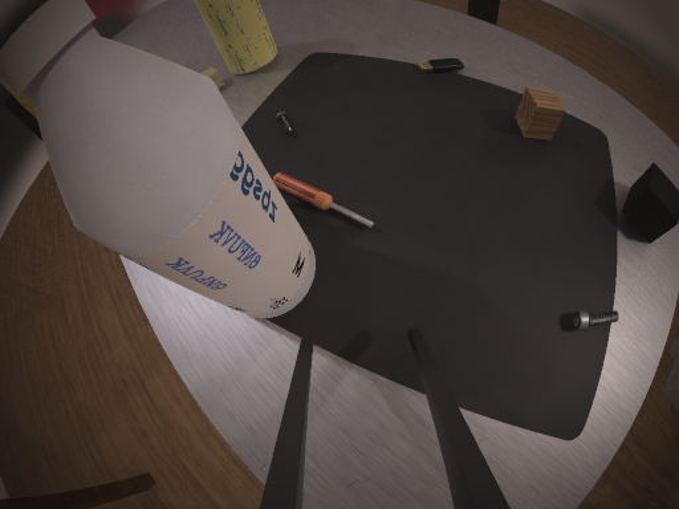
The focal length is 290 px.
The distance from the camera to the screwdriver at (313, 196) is 19 cm.
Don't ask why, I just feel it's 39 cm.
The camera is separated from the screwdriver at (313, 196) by 19 cm.
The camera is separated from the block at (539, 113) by 17 cm.
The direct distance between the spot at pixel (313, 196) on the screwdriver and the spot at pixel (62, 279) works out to 242 cm.
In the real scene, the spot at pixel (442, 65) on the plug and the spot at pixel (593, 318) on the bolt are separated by 26 cm, point to point.
